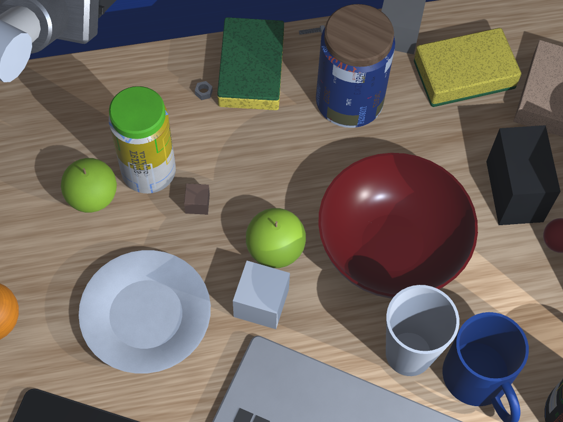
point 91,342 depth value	1.159 metres
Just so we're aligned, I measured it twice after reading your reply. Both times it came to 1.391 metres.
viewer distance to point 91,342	1.391 metres
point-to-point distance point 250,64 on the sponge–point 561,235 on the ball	0.505 metres
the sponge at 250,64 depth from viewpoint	1.565 metres
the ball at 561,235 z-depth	1.443 metres
